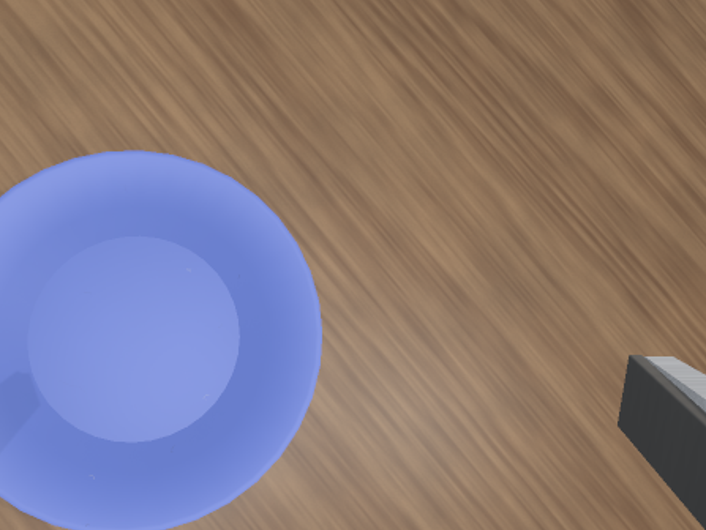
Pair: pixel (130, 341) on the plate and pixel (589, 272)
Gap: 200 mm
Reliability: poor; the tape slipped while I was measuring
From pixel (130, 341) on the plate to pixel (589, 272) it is 253 mm.
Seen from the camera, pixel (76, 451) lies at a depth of 302 mm.
